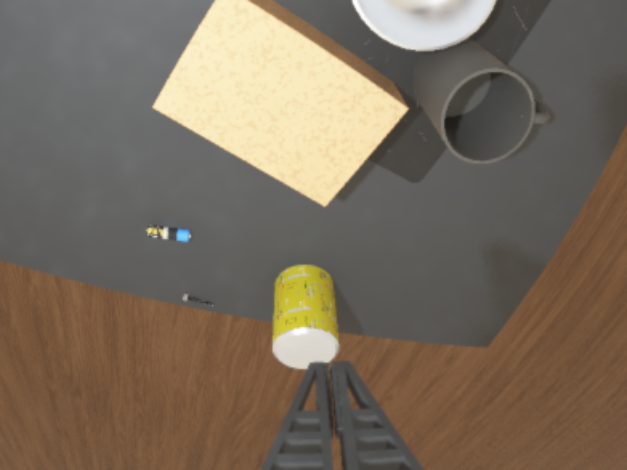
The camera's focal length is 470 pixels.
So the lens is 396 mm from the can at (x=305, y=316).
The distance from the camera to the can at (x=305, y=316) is 396 mm.
